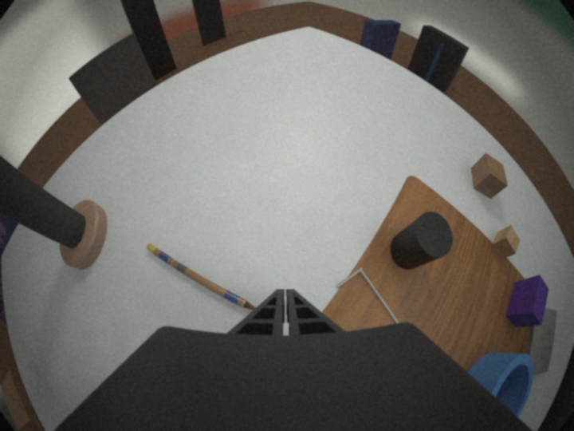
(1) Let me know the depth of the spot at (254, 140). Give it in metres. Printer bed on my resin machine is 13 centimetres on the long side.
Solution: 0.242 metres
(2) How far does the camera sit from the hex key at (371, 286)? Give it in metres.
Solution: 0.171 metres
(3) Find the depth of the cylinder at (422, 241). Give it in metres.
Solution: 0.138 metres
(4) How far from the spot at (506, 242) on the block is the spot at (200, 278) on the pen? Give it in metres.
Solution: 0.337 metres
